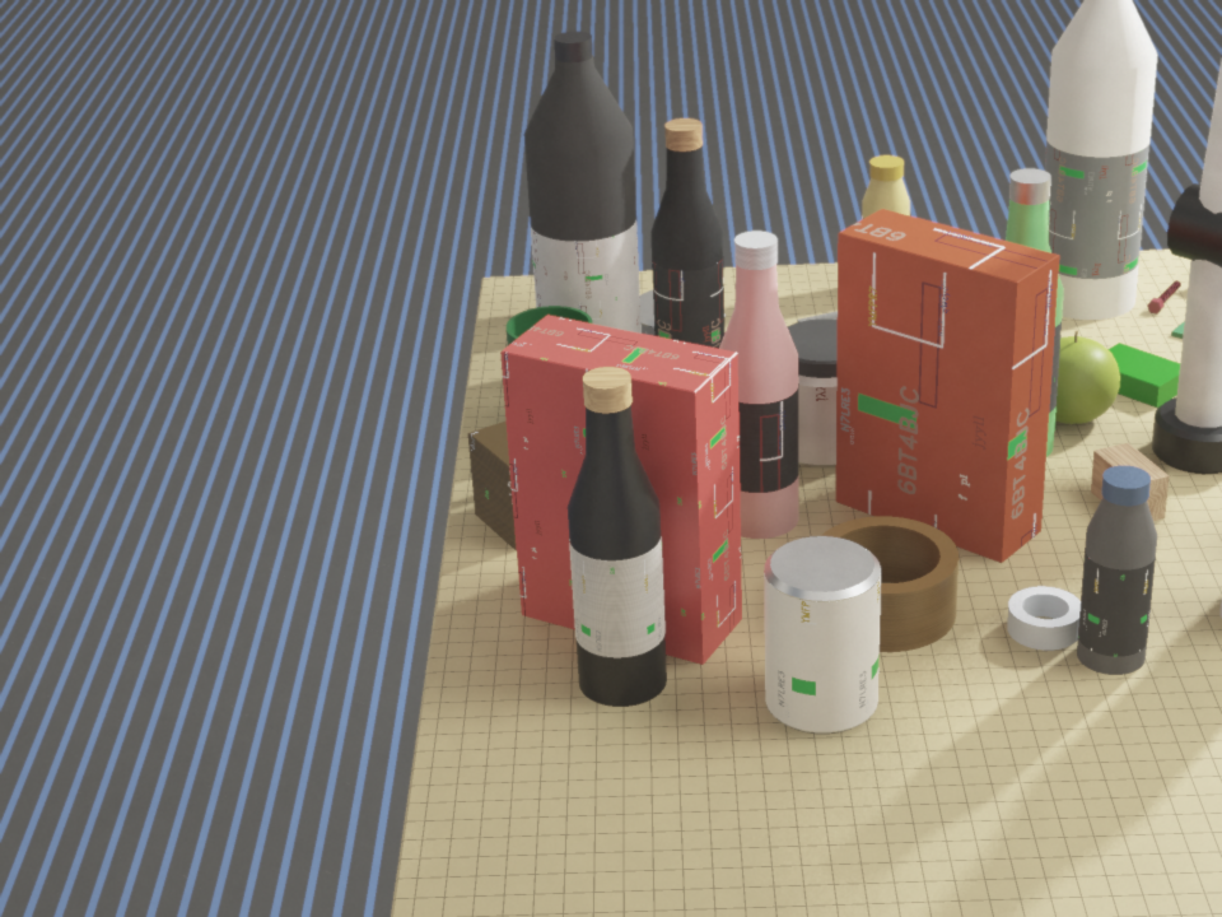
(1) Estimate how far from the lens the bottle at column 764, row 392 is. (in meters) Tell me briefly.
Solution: 1.48 meters, roughly.
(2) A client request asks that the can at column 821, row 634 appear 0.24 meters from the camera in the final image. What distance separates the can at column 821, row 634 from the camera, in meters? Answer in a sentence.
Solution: It's roughly 1.29 meters from the lens.
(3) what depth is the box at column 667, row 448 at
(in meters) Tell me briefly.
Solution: Looks like 1.33 meters.
